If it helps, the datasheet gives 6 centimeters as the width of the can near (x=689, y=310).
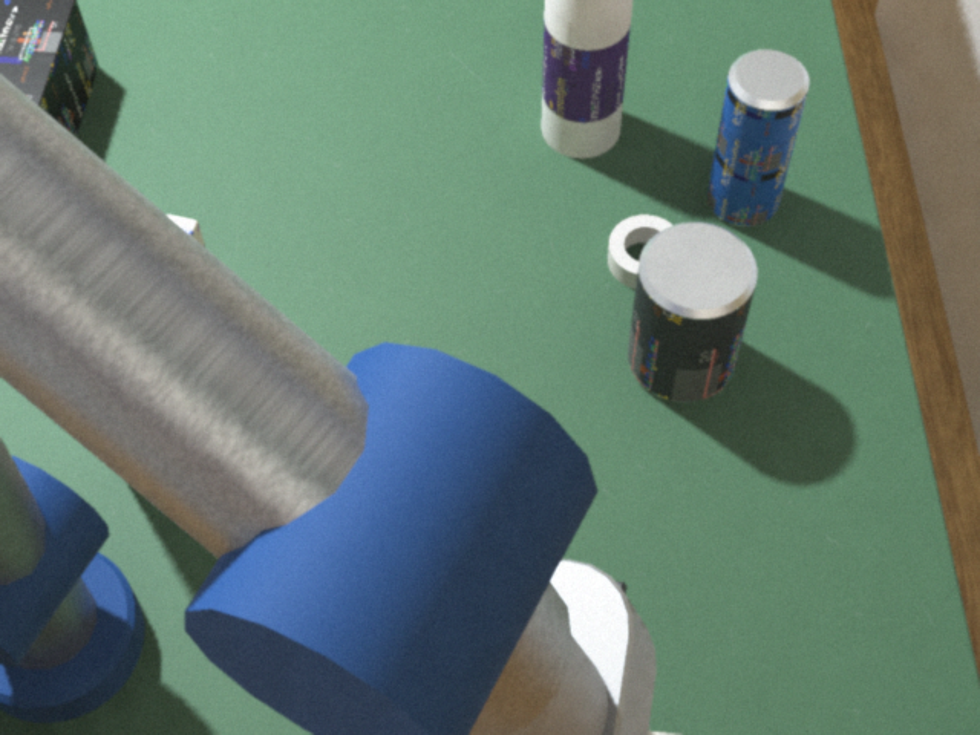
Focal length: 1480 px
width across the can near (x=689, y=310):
6 centimeters
